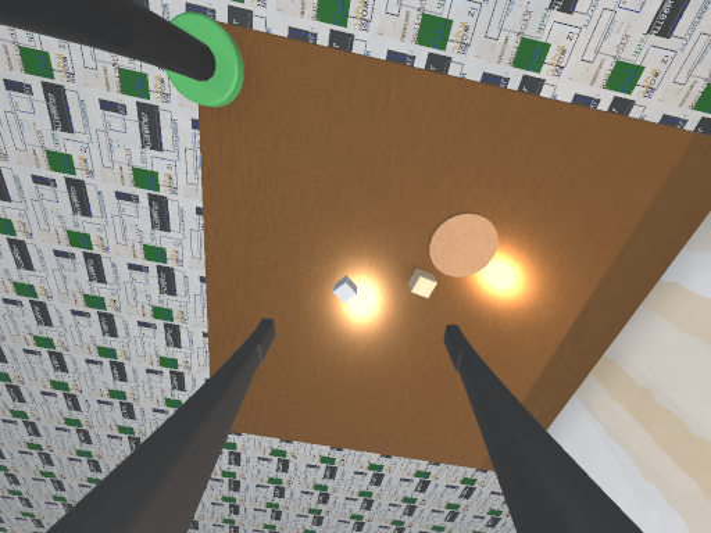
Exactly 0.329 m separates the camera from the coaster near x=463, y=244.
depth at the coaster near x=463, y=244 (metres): 0.329
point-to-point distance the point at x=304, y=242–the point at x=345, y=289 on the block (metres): 0.078
